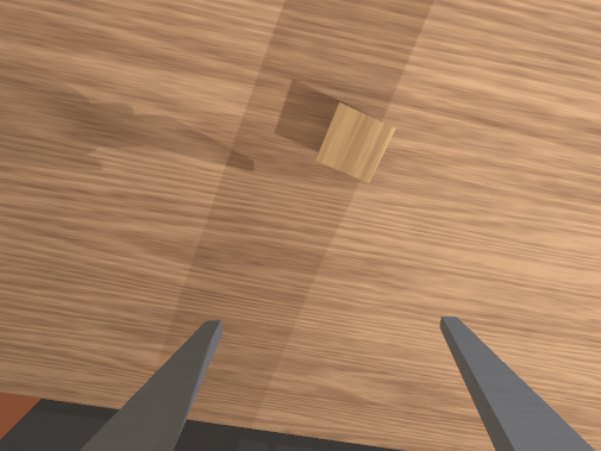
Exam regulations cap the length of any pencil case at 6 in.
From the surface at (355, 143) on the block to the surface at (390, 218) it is 4 in.
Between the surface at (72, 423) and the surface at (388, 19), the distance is 27 in.
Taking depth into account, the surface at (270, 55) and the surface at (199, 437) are 22 in apart.
